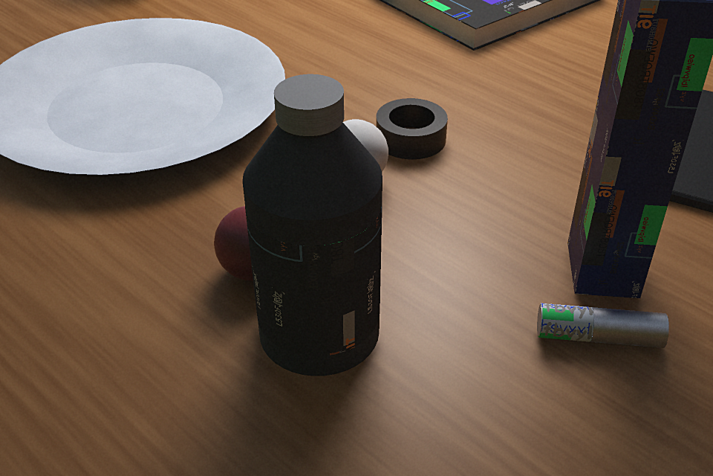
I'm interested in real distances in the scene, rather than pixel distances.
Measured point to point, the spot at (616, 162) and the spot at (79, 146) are 36.4 centimetres apart.
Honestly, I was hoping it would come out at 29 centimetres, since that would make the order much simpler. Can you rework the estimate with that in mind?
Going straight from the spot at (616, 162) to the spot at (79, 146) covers 36.4 centimetres.
